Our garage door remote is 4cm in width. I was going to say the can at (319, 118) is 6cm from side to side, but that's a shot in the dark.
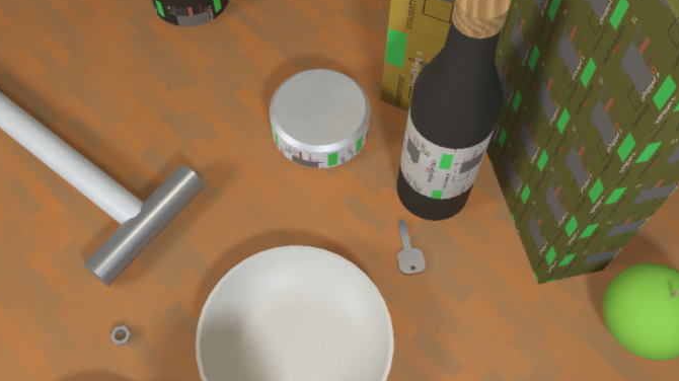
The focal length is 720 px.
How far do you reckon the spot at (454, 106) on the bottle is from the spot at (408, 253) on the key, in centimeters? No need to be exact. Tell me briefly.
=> About 16cm.
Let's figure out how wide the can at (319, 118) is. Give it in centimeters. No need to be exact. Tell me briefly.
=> It's about 8cm across.
